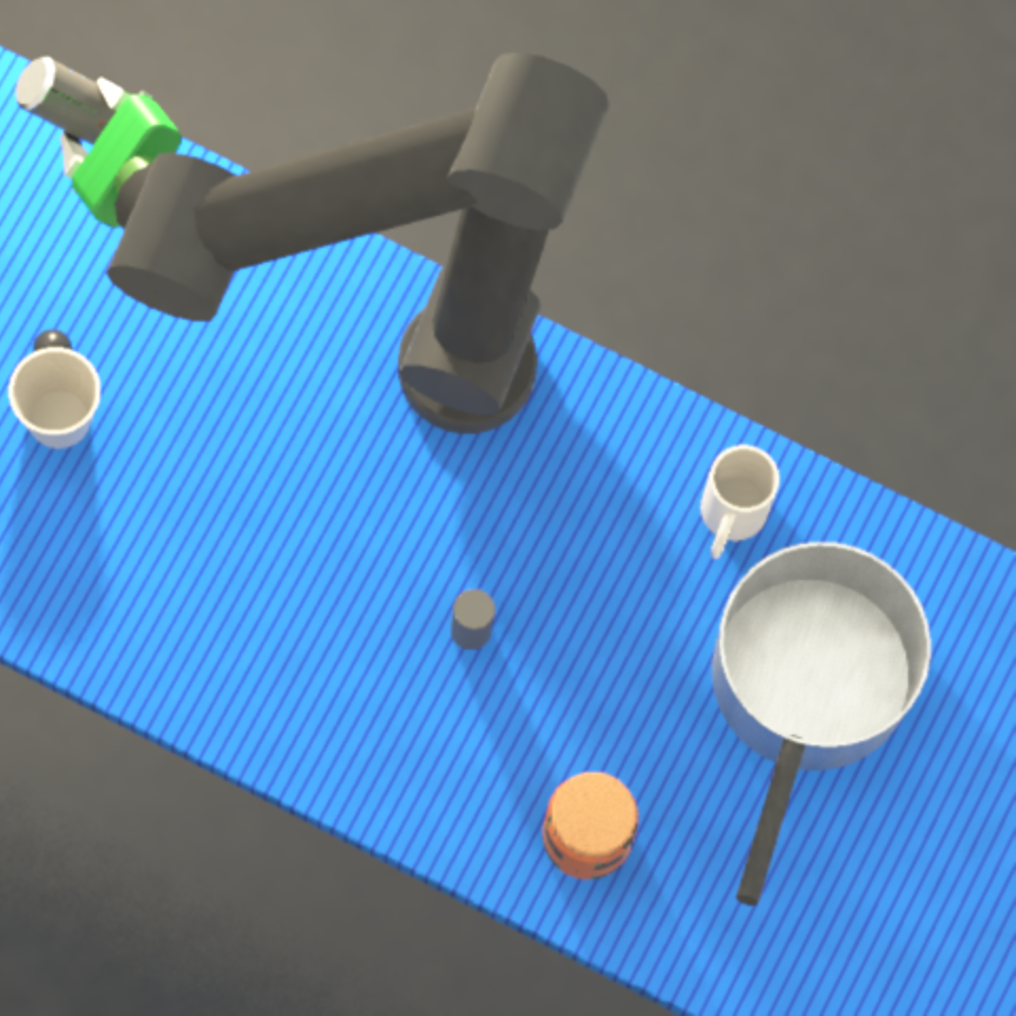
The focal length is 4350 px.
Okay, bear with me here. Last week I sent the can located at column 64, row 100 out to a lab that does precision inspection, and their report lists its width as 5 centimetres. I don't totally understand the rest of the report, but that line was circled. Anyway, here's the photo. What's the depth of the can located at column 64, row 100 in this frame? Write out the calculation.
Physical size ≈ 5.0 cm (given)
Endpoints: (52, 124), (78, 74)
Size in the image = √((78 - 52)² + (124 - 74)²) = 56 px
Depth = focal length × physical size / size in the image = 4350 × 5.0 / 56 = 388.4 cm
